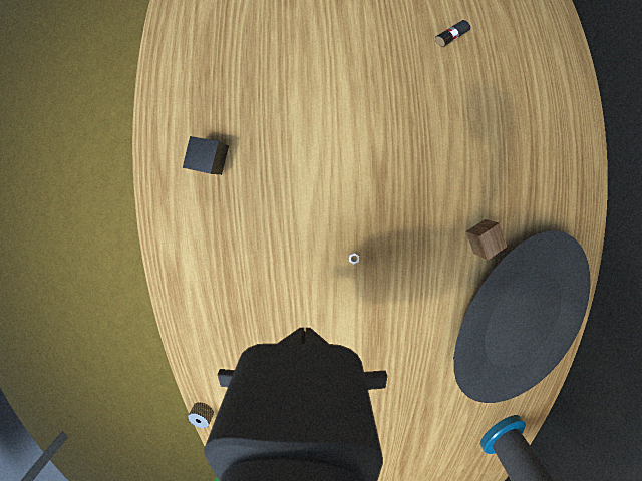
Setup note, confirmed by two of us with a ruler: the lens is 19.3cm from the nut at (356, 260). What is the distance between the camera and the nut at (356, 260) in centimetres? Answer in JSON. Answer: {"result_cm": 19.3}
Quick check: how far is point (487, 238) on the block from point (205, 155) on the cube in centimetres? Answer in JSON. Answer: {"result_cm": 20.3}
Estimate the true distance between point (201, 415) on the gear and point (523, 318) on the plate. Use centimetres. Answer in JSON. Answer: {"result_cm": 32.6}
